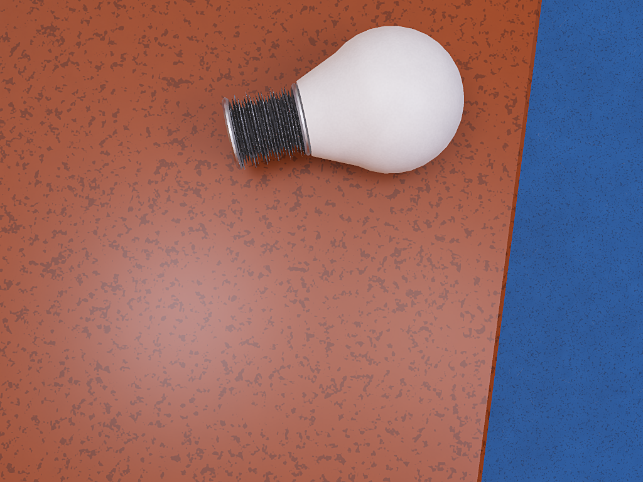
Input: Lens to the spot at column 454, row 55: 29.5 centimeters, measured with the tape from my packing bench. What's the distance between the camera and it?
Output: 29.5 centimeters.
